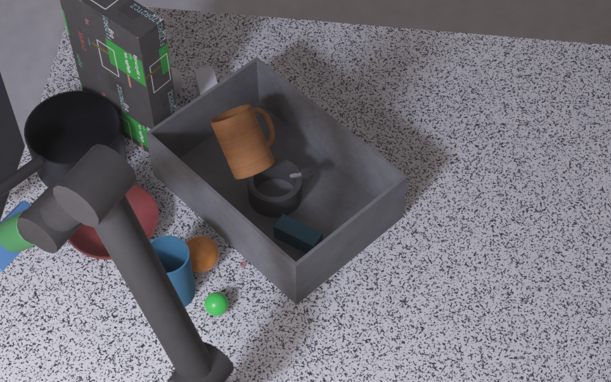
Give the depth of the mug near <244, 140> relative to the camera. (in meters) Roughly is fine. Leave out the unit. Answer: 1.9
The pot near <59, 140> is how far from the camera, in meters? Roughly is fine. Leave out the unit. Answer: 2.1
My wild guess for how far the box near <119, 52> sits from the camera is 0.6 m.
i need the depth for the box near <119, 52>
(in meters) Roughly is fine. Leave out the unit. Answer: 1.9
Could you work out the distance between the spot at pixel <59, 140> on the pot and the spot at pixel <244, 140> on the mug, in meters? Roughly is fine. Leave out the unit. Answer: 0.4
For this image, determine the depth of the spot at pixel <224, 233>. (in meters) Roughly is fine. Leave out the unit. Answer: 1.9
